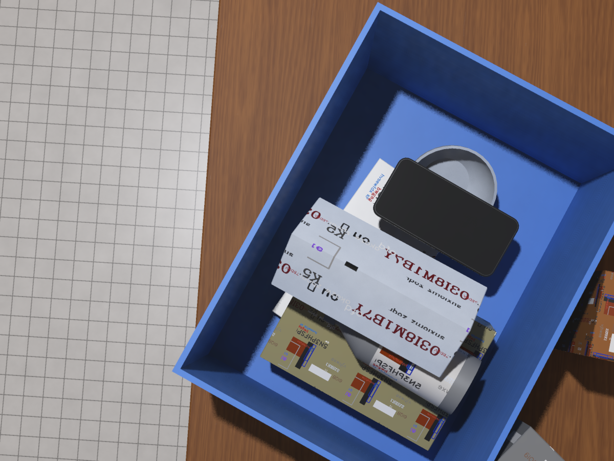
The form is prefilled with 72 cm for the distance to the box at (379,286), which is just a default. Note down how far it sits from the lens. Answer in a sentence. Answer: It's about 83.5 cm away.
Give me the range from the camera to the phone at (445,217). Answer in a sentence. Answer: It's roughly 96.7 cm from the lens.
